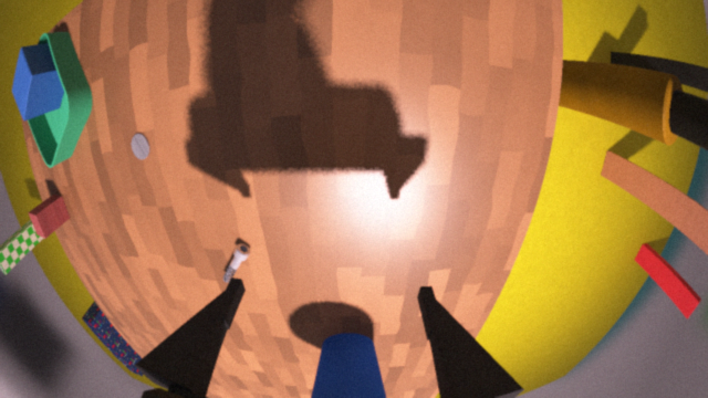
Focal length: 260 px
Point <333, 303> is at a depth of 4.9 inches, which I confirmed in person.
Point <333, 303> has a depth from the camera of 4.9 inches.
